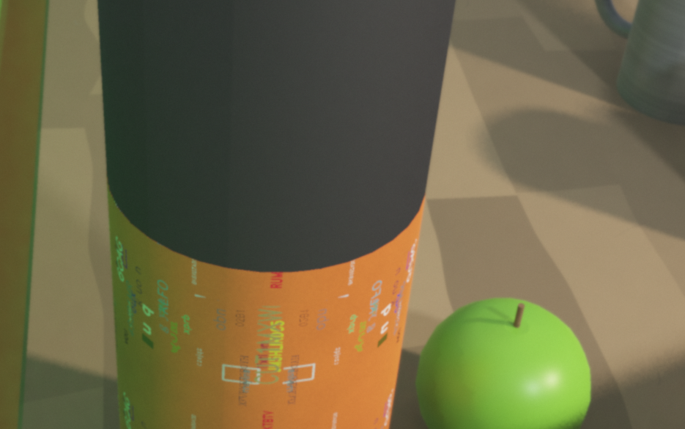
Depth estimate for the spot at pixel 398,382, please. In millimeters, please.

474

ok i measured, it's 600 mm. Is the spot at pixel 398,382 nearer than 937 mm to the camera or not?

yes

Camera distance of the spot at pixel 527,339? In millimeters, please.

523

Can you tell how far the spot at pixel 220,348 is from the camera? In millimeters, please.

386

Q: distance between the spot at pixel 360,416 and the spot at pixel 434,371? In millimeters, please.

108

